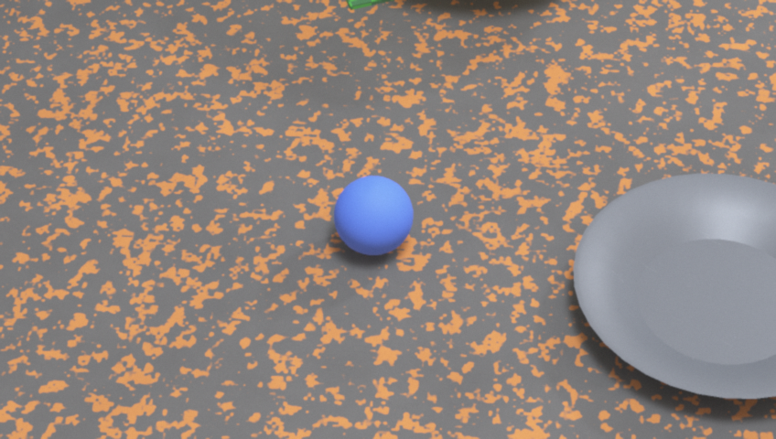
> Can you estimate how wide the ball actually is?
In reality, the ball is 0.039 metres wide.
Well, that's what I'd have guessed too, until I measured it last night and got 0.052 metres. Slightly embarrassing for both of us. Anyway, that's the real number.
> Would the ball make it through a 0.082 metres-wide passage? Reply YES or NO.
YES
